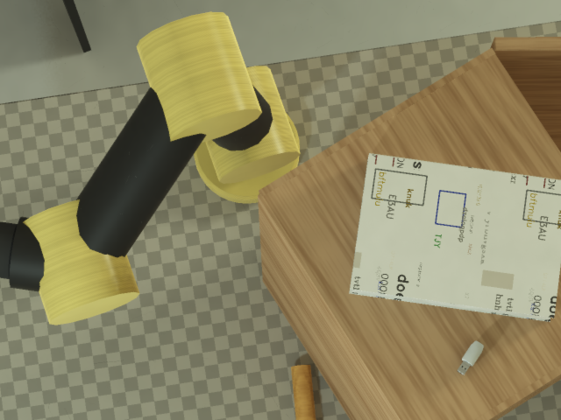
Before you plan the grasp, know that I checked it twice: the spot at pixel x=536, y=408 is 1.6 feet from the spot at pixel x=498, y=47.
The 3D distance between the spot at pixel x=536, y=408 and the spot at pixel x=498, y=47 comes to 1.6 feet.
